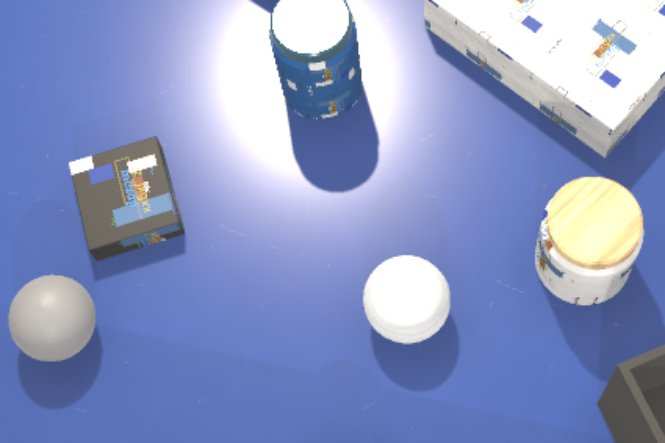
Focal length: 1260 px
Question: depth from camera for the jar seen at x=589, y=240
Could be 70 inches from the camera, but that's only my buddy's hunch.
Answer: about 35.7 inches

